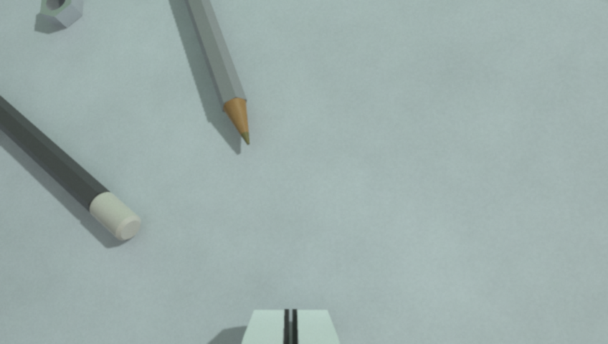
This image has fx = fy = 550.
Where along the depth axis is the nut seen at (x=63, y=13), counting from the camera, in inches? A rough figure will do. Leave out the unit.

8

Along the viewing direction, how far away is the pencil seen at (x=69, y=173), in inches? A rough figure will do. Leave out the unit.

7

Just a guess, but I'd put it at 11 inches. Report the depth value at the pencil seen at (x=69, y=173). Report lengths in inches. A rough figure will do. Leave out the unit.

7

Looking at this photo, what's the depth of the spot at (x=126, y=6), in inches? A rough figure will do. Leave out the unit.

8

